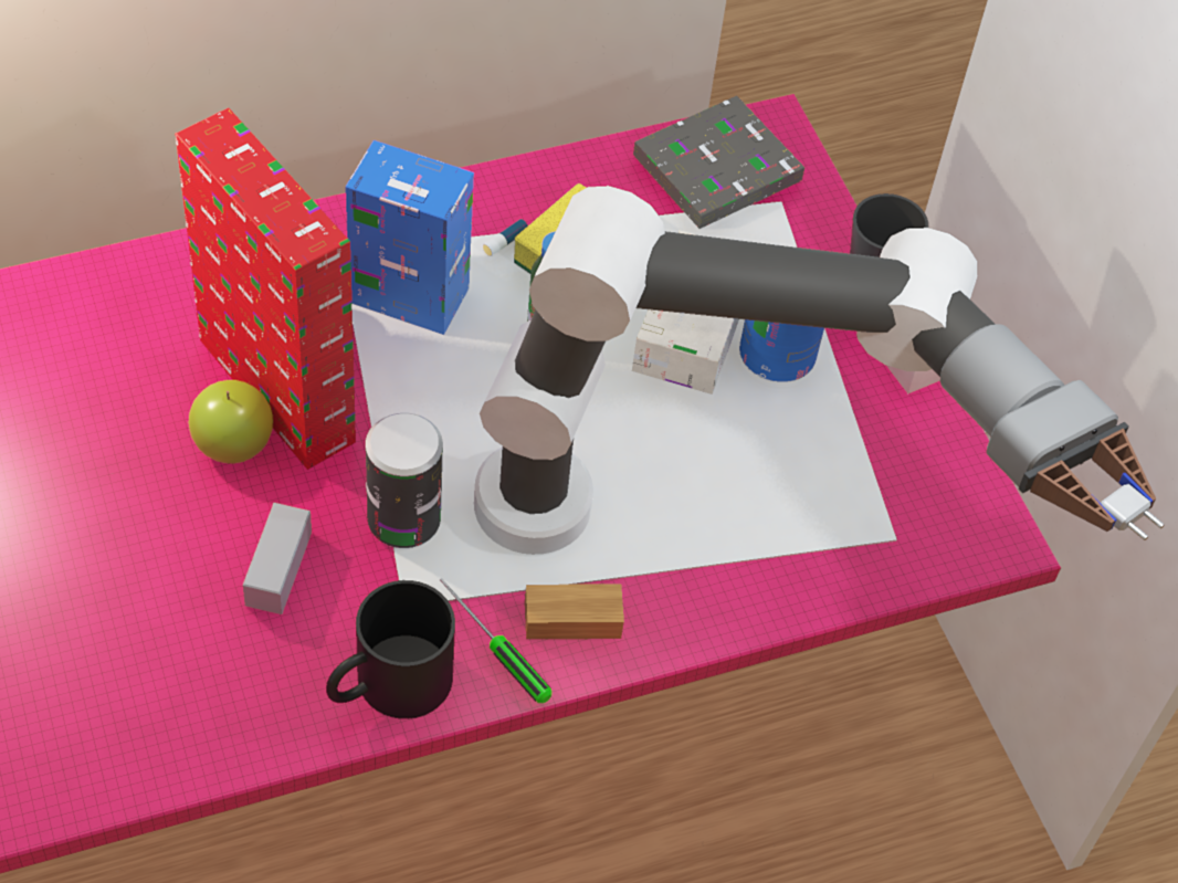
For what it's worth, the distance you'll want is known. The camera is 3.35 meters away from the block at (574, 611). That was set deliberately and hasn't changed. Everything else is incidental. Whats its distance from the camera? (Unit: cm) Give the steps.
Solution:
Distance from the camera ≈ 335.0 cm, as given
There's nothing to calculate: the depth is 335.0 cm.
